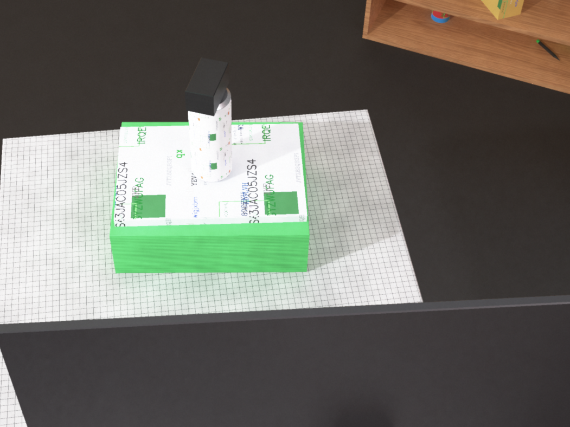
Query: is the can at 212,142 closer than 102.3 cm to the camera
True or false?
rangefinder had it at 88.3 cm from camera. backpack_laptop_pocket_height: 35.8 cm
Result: True.
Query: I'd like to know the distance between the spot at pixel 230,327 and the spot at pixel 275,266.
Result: I get 42.4 cm.
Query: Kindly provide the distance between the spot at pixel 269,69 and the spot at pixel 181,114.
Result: 20.7 cm
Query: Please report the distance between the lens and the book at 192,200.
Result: The depth is 91.1 cm.
